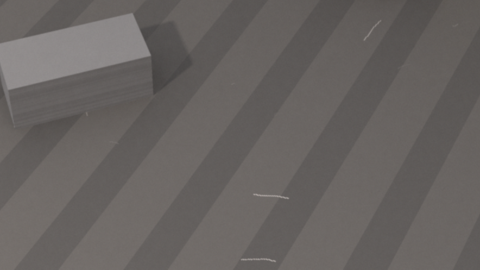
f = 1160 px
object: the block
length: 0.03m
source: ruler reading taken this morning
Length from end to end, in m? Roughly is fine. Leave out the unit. 0.03
